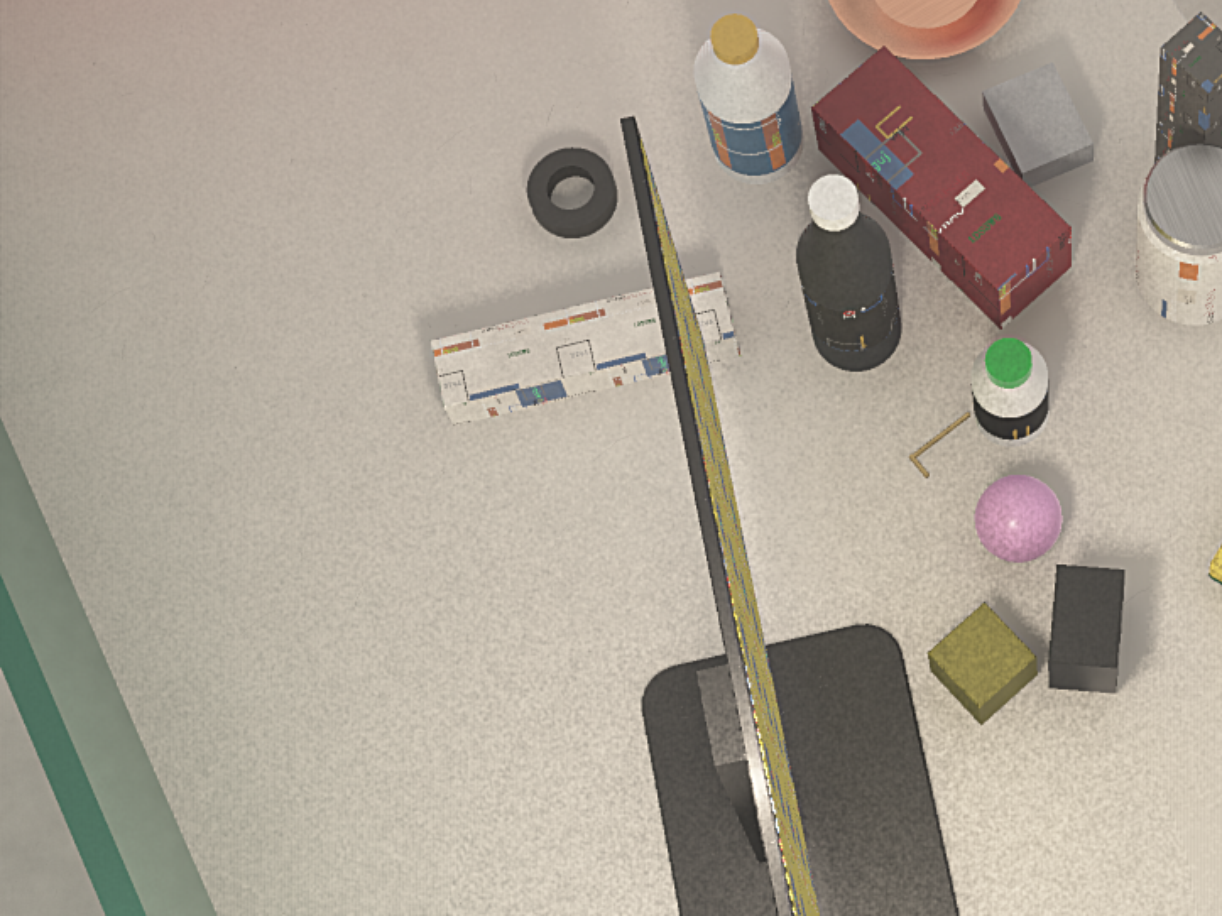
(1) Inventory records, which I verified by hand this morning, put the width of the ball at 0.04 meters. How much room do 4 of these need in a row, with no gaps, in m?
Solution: 0.16 meters
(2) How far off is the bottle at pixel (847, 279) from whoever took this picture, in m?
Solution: 1.54 meters
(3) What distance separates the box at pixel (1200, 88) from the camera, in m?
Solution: 1.54 meters
